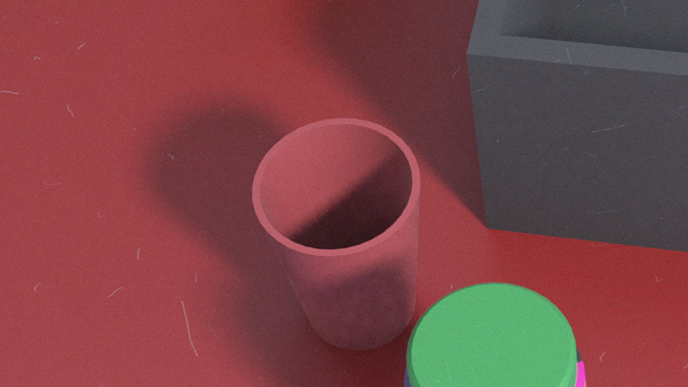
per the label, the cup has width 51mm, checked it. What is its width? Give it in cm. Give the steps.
Real size = 5.1 cm (from the question)
Answer: 5.1 cm
